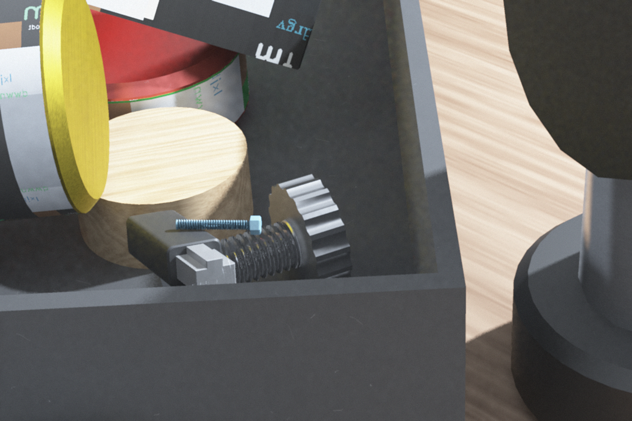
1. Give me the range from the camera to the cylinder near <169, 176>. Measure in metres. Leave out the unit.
0.445
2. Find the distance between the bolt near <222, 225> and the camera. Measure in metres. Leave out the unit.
0.388
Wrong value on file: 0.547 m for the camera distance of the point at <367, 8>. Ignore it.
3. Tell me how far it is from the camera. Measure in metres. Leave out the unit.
0.593
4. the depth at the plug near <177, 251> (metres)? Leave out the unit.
0.376
